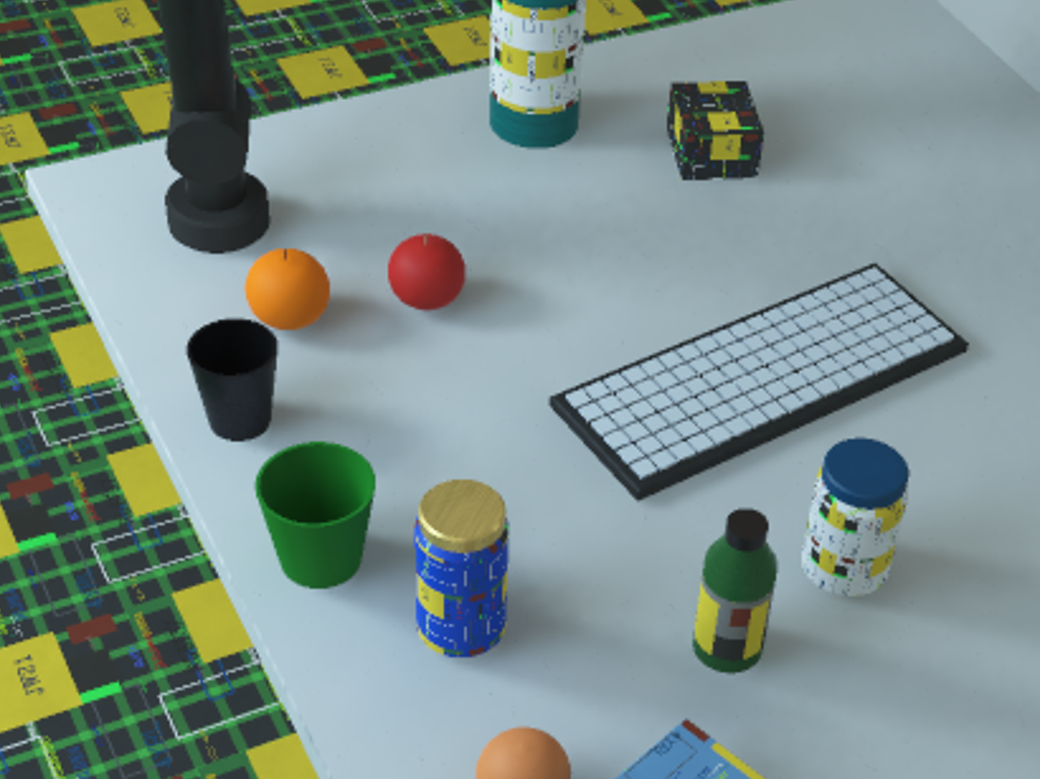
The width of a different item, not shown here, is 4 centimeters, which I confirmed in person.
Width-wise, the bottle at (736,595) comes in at 5 centimeters.
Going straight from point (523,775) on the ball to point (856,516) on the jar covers 32 centimeters.
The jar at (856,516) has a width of 6 centimeters.
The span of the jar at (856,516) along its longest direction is 12 centimeters.
